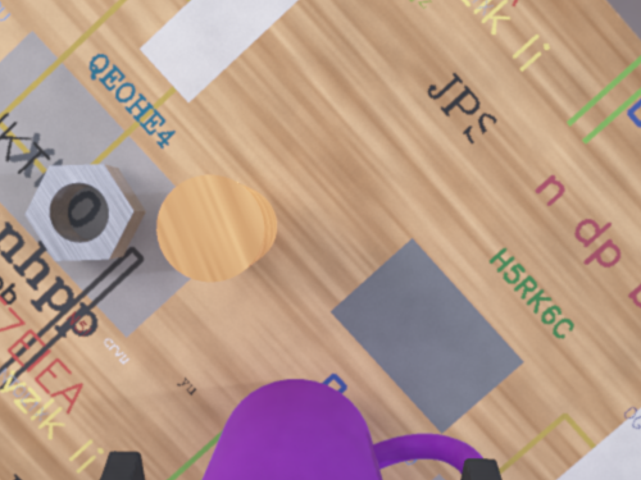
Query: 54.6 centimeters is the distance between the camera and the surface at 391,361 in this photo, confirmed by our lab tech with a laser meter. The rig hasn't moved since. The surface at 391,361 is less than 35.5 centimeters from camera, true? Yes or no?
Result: No.
